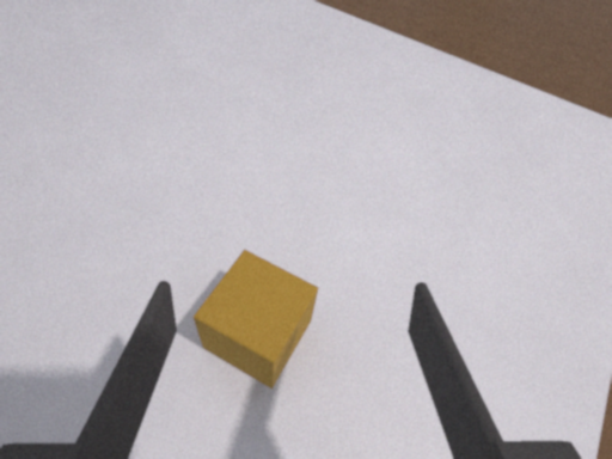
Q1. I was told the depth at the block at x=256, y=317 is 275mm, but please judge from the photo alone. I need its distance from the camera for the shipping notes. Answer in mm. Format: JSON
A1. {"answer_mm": 198}

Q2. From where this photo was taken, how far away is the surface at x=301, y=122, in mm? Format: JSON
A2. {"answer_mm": 341}

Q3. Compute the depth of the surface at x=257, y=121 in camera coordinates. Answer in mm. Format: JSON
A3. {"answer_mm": 338}

